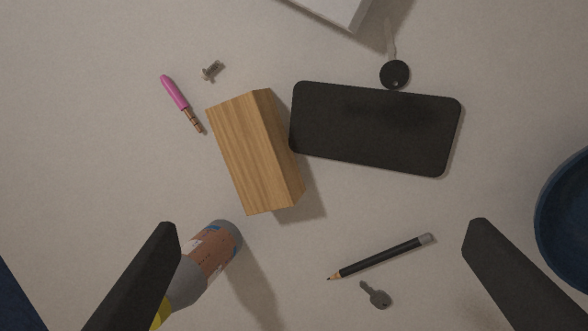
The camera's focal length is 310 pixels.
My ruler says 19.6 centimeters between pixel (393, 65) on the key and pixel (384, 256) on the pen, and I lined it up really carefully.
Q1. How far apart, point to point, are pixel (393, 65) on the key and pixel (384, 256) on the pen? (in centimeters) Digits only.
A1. 19.6

